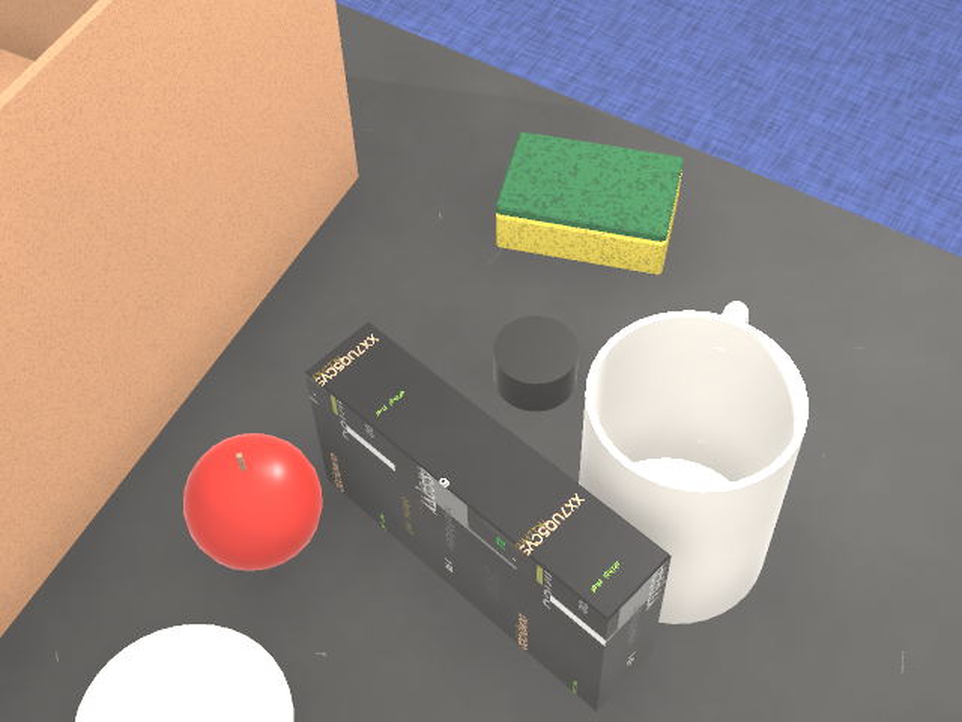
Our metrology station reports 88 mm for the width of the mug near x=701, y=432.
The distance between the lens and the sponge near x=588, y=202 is 681 mm.
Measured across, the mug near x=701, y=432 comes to 88 mm.
